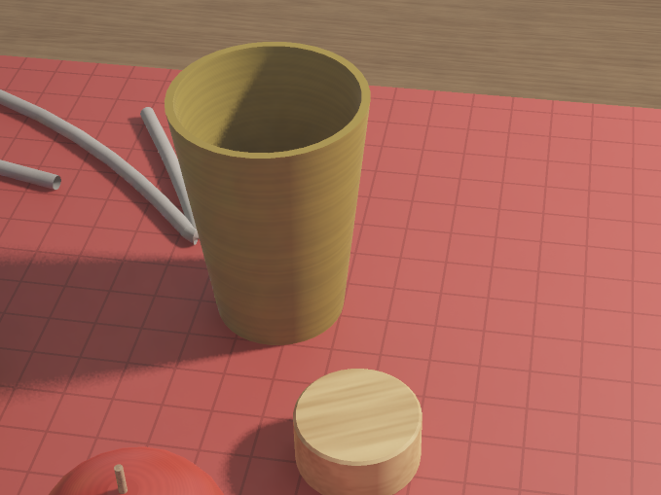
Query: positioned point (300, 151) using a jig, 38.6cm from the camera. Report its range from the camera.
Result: In camera coordinates, point (300, 151) has a depth of 38.6cm.
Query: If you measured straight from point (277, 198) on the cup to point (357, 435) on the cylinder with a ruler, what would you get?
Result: The segment joining point (277, 198) on the cup and point (357, 435) on the cylinder has a length of 7.6cm.
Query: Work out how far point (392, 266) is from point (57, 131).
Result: The 3D distance between point (392, 266) and point (57, 131) comes to 16.3cm.
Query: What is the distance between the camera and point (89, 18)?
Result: The depth of point (89, 18) is 209.8cm.
